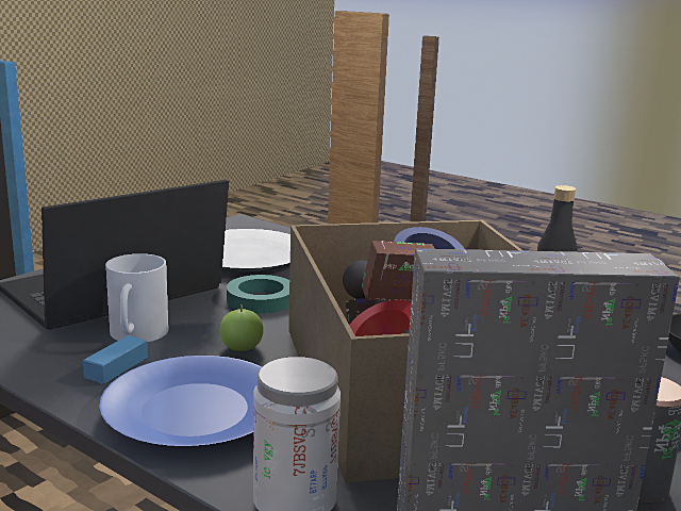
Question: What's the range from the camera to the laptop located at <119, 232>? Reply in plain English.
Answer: The distance between the lens and the laptop located at <119, 232> is 121.7 centimeters.

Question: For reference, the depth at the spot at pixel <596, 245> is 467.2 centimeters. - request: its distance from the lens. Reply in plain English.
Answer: The camera depth at the spot at pixel <596, 245> is 467.2 centimeters.

